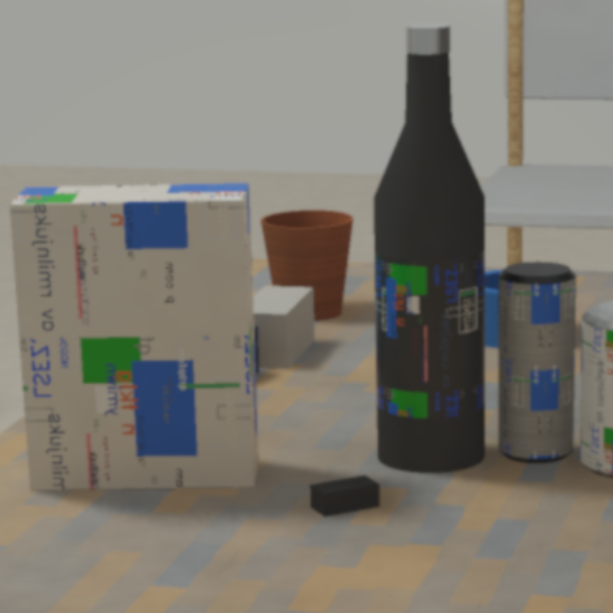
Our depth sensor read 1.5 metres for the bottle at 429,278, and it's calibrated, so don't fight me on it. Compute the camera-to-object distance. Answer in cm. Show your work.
Depth = 150.0 cm (given)
So the depth is 150.0 cm.
